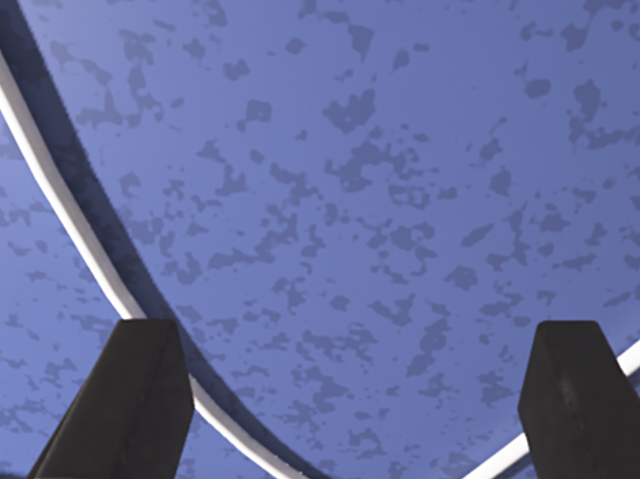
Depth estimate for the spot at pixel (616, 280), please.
16.6 cm
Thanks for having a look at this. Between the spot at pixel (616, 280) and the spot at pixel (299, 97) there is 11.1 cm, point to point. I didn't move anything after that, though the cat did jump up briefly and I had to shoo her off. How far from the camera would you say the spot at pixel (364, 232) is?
17.5 cm
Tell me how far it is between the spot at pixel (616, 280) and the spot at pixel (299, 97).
11.1 cm
